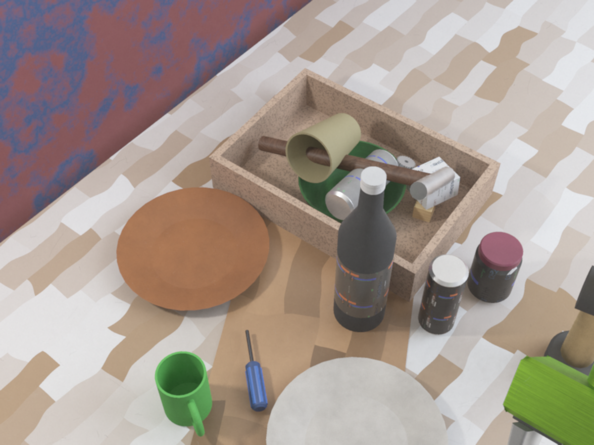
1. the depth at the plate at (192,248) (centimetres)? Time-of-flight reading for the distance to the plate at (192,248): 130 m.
It looks closer to 126.1 cm, so I'd double-check that 130 m.
